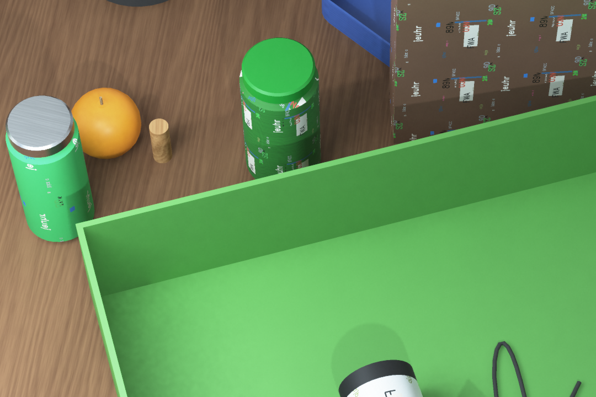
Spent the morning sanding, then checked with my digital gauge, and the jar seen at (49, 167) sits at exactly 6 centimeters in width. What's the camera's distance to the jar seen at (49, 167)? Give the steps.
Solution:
Real size = 6.0 cm (from the question)
Edge pixels: (15, 177), (84, 159)
Size in pixels = sqrt((84 - 15)^2 + (177 - 159)^2) = 71 px
Focal length ≈ 1970 px
Depth = focal length * real size / size in pixels = 1970 * 6.0 / 71 = 166.5 cm
